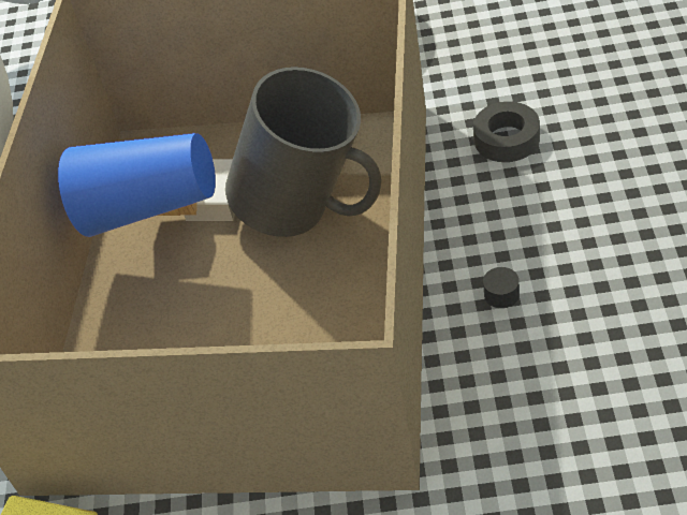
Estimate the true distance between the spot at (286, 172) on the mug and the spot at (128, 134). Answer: Approximately 26.3 cm.
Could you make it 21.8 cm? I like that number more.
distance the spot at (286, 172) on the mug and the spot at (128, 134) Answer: Approximately 26.3 cm.
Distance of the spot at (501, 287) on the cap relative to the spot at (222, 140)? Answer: Approximately 32.6 cm.
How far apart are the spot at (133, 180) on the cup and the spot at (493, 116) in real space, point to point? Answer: Approximately 33.1 cm.
